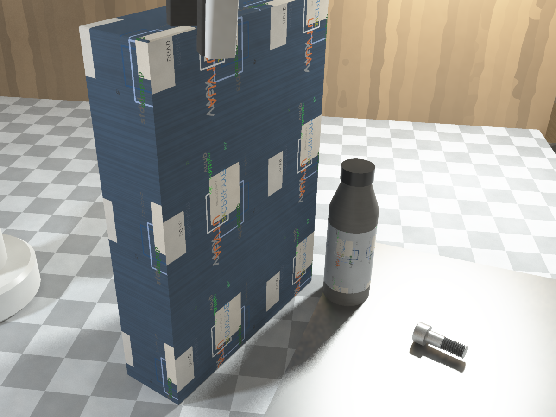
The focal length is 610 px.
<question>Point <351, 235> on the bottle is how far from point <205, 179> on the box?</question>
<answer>177 mm.</answer>
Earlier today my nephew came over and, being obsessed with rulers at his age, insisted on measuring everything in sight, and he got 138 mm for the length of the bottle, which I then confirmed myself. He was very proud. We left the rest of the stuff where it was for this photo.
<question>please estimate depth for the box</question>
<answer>400 mm.</answer>
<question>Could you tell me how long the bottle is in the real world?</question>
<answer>138 mm.</answer>
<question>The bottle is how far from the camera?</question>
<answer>523 mm.</answer>
